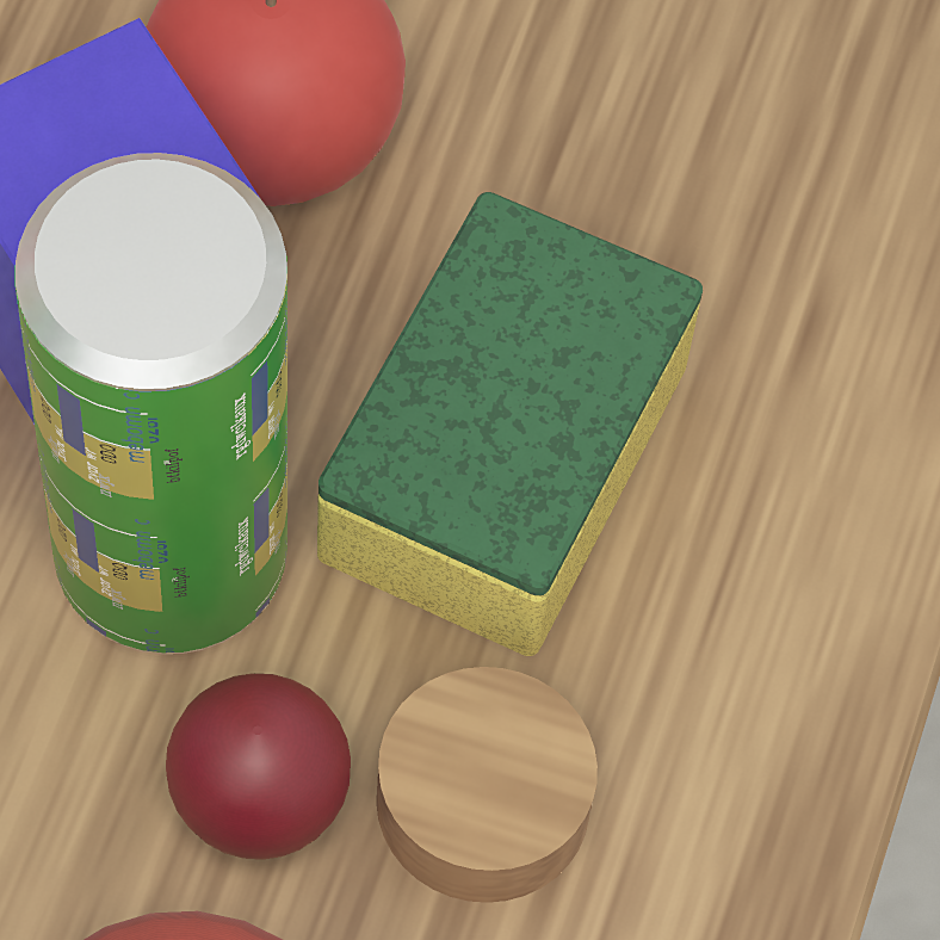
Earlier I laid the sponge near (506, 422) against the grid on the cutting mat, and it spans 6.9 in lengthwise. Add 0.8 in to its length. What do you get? 7.7 in.
